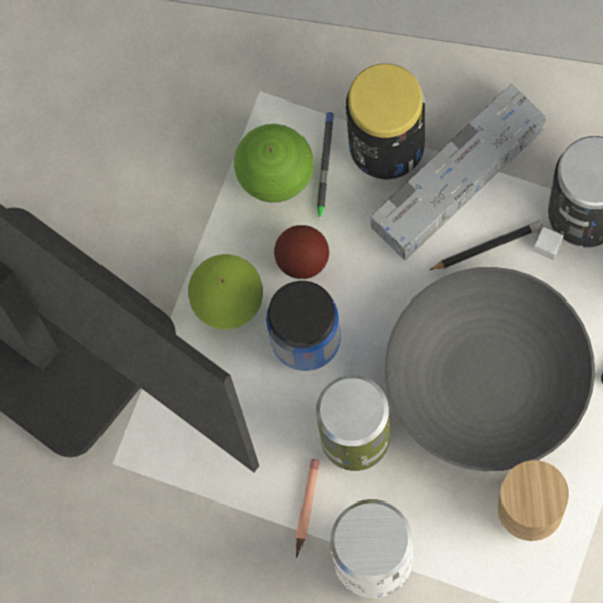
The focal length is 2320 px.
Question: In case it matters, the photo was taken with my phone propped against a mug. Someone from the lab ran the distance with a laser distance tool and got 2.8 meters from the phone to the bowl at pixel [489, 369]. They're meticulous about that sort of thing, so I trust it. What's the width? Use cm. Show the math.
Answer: Distance from the camera ≈ 280.0 cm (from the question)
Endpoints: (385, 369), (594, 369)
Span in pixels = 594 − 385 = 209 px
True span = distance from the camera × span in pixels / focal length = 280.0 × 209 / 2320 = 25.2 cm
